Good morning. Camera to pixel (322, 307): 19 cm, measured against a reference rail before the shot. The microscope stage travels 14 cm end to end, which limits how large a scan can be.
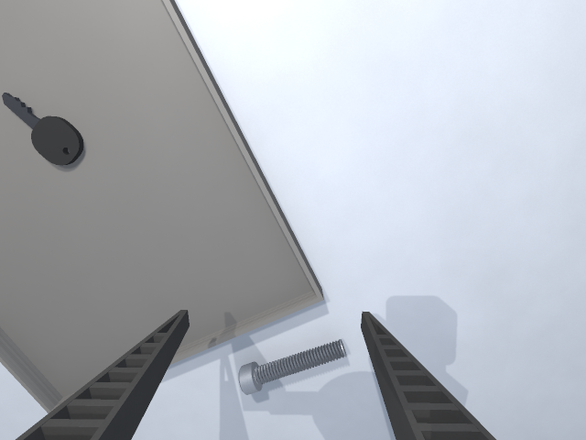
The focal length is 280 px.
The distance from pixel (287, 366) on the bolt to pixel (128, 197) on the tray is 14.8 cm.
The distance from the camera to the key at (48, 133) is 15.4 cm.
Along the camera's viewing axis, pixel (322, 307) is 19 cm out.
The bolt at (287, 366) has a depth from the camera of 18.8 cm.
